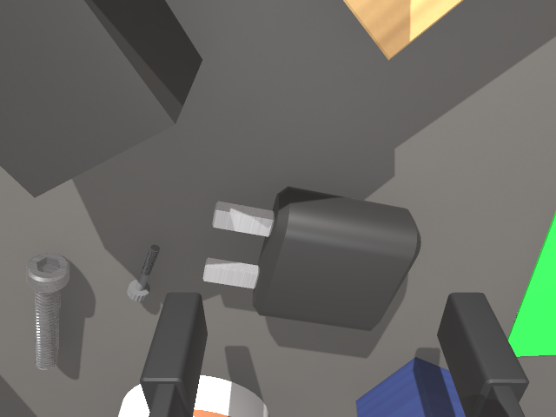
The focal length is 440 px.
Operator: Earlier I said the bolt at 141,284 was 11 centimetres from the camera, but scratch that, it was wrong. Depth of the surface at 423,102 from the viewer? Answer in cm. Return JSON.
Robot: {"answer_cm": 11.1}
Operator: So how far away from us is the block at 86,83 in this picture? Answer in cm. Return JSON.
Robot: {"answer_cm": 7.3}
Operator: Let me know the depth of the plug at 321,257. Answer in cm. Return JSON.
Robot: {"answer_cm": 11.7}
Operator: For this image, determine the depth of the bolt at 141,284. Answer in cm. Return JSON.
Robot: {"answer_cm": 14.4}
